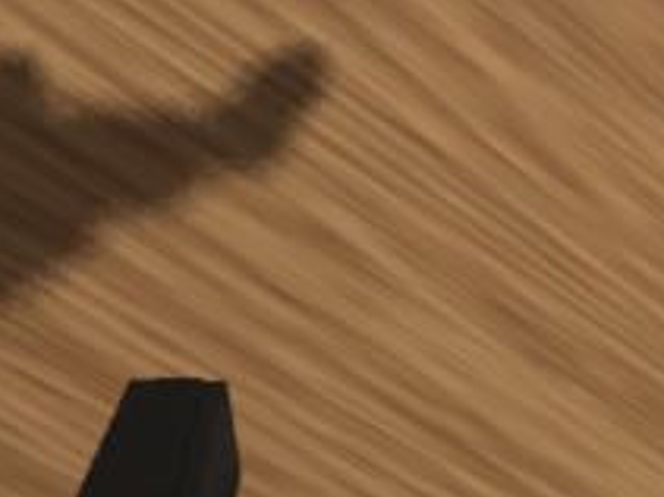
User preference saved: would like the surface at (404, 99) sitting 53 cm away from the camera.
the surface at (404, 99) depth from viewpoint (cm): 31
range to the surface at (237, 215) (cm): 34
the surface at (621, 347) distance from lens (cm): 36
